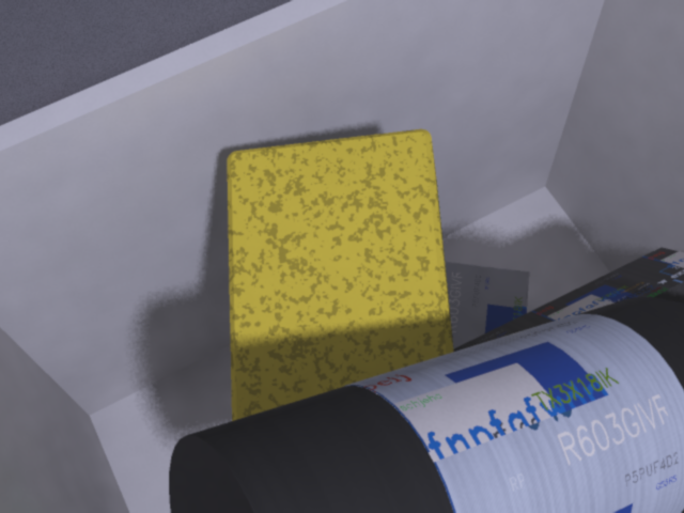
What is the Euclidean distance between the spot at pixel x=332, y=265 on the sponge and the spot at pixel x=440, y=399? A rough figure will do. Roughly 0.09 meters.
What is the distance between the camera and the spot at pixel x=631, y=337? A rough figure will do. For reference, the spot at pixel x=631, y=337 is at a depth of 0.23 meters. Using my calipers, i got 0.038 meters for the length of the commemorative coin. 0.23 meters.
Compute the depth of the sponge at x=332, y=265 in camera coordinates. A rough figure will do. Roughly 0.28 meters.
